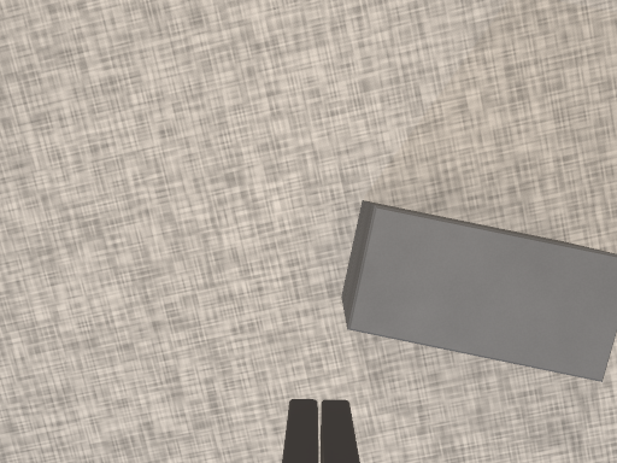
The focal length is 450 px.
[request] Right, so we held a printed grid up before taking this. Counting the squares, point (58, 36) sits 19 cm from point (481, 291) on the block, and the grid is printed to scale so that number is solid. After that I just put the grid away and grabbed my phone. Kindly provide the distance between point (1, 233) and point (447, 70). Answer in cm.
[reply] 19.9 centimeters.
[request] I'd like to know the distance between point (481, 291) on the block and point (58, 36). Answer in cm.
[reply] 19 centimeters.
